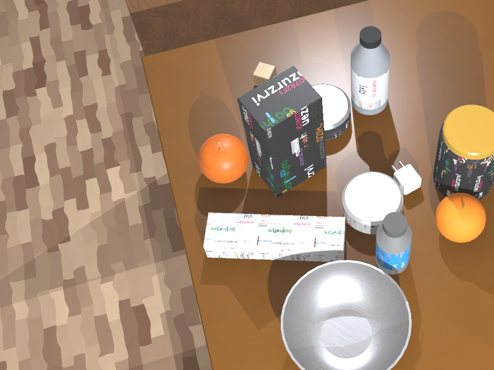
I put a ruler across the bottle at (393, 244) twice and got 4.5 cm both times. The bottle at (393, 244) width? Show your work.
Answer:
Real span = 4.5 cm (your figure)
So the width is 4.5 cm.
